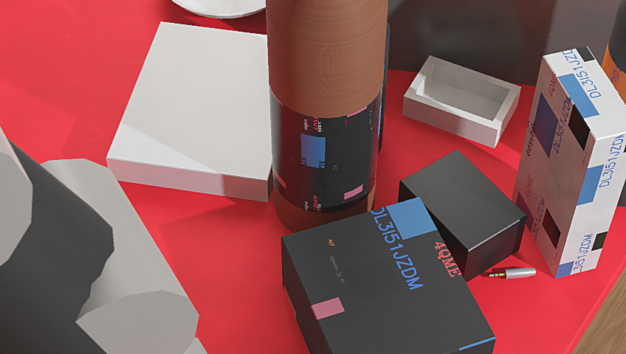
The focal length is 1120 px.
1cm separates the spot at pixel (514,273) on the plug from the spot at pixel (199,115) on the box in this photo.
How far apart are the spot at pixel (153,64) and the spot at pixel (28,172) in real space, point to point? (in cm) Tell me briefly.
Roughly 60.6cm.
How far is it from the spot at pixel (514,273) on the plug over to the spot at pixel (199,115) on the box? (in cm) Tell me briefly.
Roughly 31.1cm. The 1cm figure must have the wrong number or unit.
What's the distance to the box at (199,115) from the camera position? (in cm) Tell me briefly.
The depth is 100.4cm.
